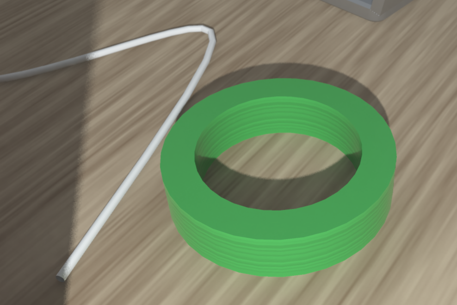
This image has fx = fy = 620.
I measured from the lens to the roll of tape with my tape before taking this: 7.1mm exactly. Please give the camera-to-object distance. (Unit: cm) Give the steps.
7.1mm can't be right, so I'll go by the picture.
True size ≈ 10.0 cm
Opposite edges: (162, 177), (394, 177)
Size in pixels = 394 − 162 = 232 px
Distance = focal length × true size / size in pixels = 620 × 10.0 / 232 = 26.7 cm
